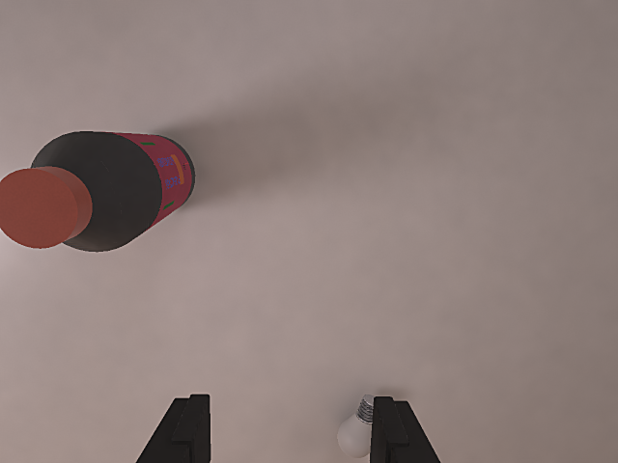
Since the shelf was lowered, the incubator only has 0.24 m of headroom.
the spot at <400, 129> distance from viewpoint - 0.322 m
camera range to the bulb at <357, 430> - 0.345 m
